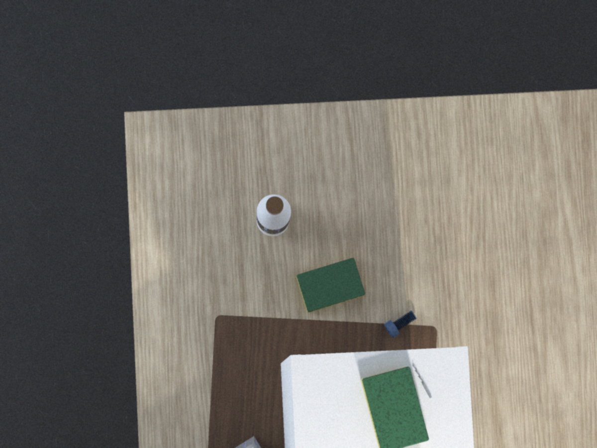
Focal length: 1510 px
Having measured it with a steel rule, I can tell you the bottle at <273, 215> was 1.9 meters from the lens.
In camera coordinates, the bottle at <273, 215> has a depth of 1.9 meters.
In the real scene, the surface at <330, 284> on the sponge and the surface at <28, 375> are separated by 0.9 meters, point to point.
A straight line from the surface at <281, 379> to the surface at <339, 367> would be 0.5 meters long.
